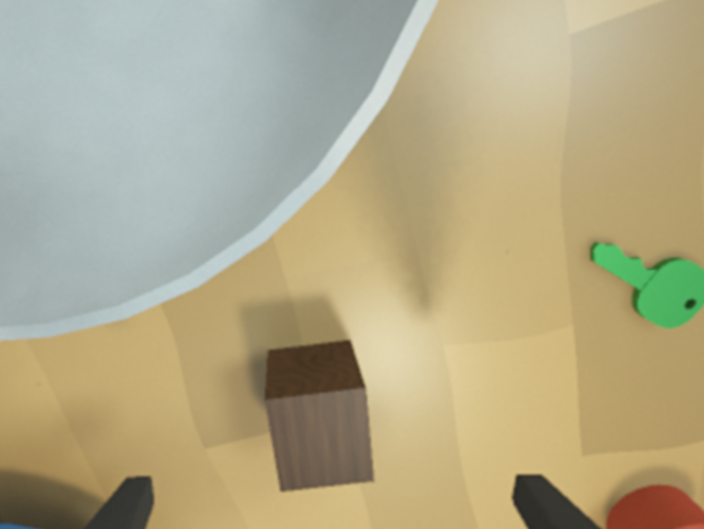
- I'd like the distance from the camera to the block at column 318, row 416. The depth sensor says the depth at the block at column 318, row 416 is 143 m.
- Roughly 143 mm. The 143 m figure must have the wrong number or unit.
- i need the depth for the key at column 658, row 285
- Roughly 181 mm.
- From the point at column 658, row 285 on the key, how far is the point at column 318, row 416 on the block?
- approx 122 mm
